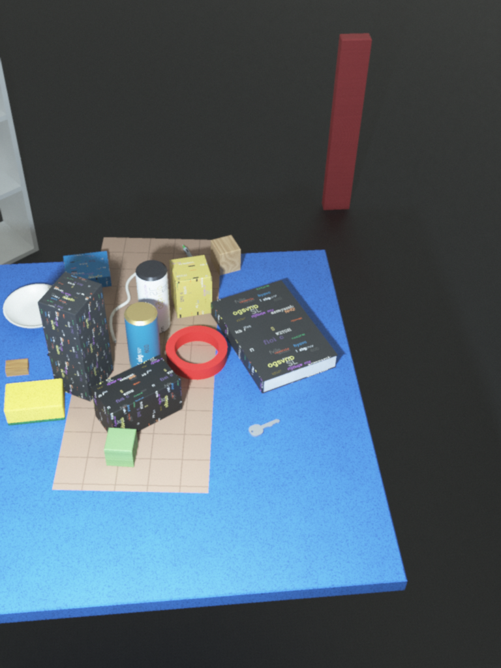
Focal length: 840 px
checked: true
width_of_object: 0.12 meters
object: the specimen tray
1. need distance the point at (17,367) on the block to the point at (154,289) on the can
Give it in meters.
0.26
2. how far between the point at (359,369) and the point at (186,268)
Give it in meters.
1.23
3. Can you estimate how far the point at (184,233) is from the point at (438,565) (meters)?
1.49
